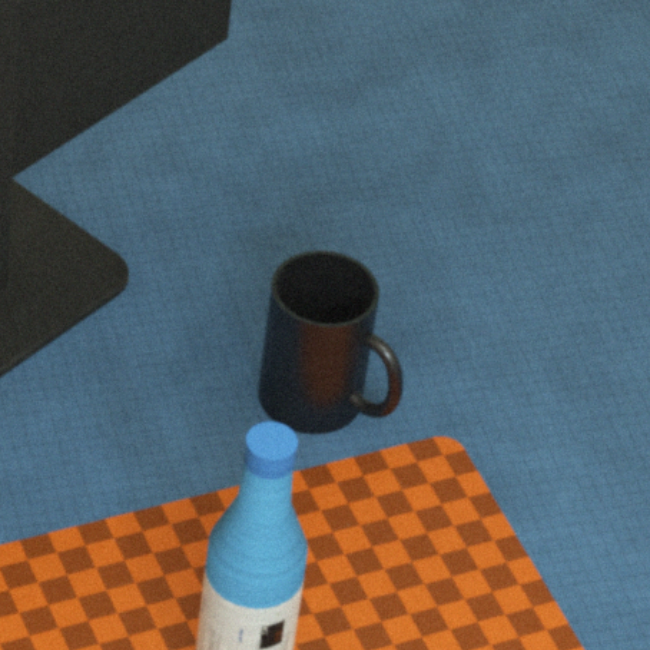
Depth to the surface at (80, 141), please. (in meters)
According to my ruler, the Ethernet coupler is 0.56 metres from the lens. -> 2.34 metres
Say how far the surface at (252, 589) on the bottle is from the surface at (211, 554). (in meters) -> 0.03 metres
